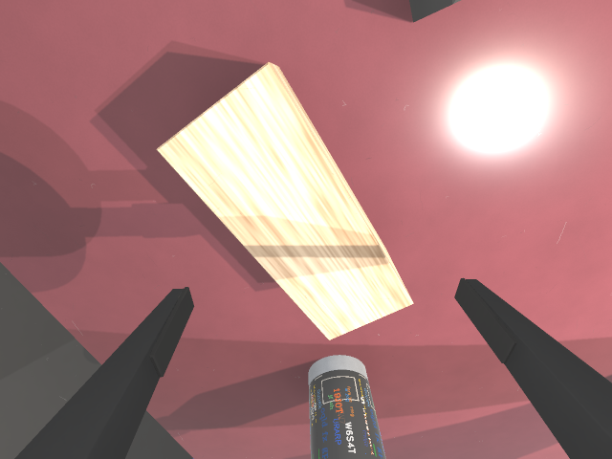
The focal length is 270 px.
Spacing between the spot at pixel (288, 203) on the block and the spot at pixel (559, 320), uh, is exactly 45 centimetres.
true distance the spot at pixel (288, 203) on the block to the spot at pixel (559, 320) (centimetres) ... 45
